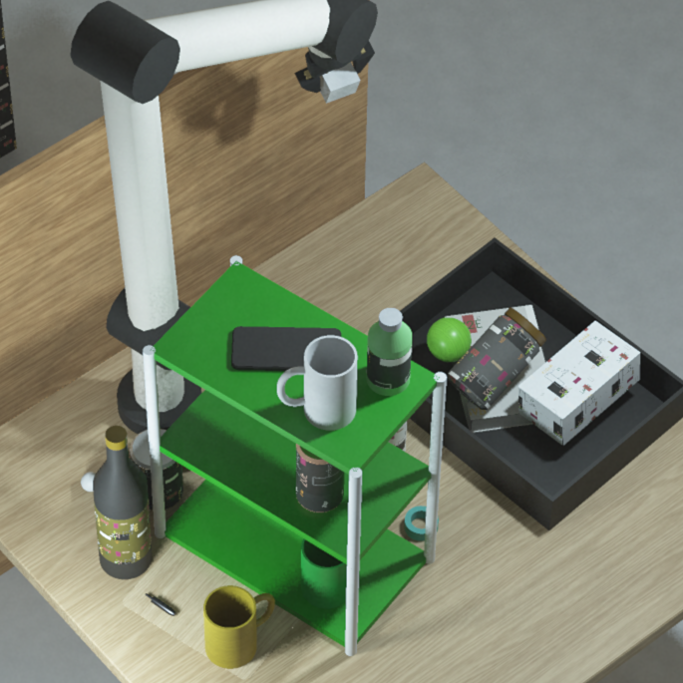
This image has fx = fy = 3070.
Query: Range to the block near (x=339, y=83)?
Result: 4.5 m
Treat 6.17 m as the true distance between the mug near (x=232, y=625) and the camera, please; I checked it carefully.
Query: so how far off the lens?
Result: 6.17 m
